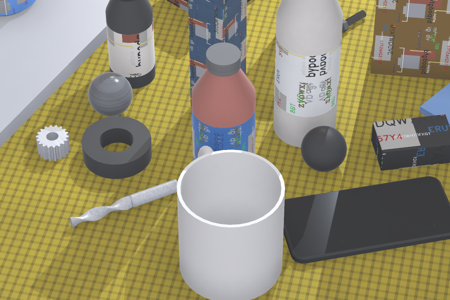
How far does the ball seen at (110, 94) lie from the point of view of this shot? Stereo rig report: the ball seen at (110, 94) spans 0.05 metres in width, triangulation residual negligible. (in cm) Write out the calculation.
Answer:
True size = 5.0 cm (from the question)
Opposite edges: (94, 78), (126, 110)
Size in the image = sqrt((126 - 94)**2 + (110 - 78)**2) = 45 px
Focal length ~ 1540 px
Distance = focal length * true size / size in the image = 1540 * 5.0 / 45 = 171.1 cm
